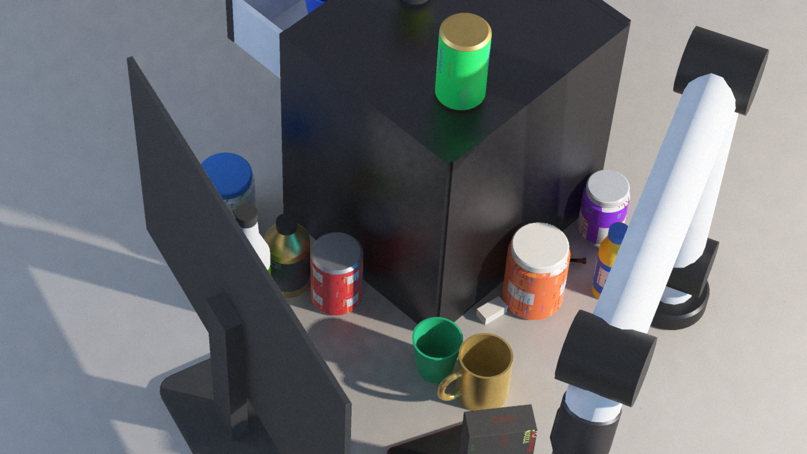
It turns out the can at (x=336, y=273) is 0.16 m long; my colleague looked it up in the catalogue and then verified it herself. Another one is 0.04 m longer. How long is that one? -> 0.2 m
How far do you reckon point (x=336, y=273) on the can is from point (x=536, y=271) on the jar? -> ~0.36 m
